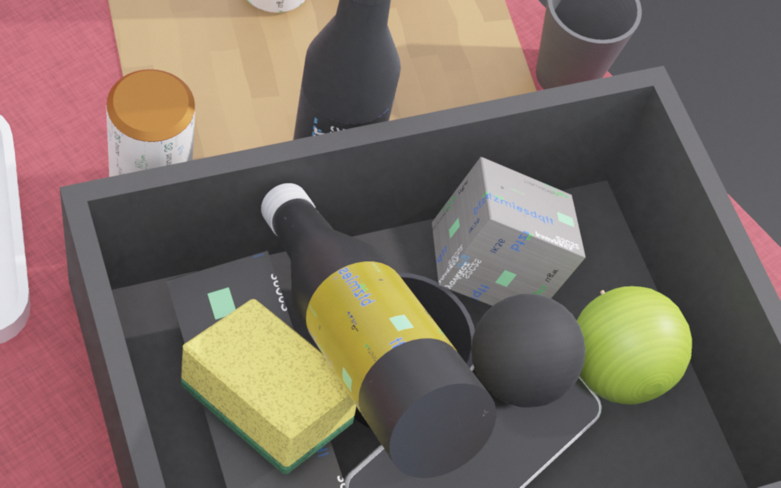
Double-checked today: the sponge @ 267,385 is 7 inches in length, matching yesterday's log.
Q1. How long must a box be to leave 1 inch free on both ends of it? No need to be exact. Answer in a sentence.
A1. That comes to 9 inches.

